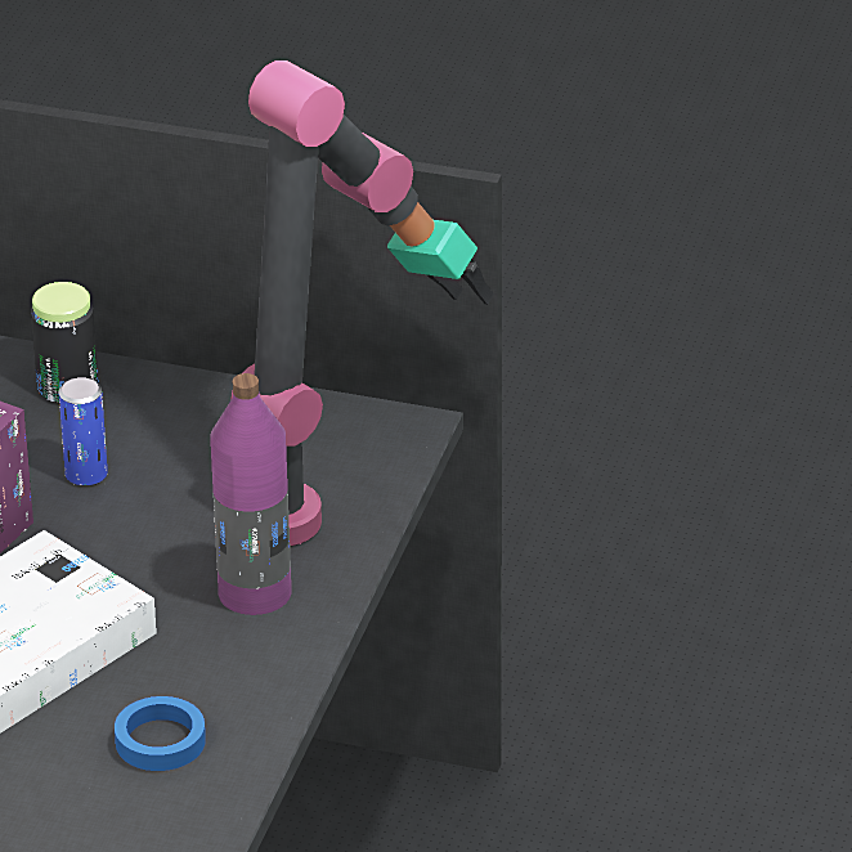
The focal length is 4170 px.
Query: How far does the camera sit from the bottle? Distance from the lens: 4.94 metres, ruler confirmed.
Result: According to the information above, 4.94 metres.
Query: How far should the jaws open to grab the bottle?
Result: 0.09 metres wide.
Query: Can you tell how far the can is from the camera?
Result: The depth is 5.2 metres.
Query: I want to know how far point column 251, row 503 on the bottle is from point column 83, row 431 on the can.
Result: I get 0.35 metres.
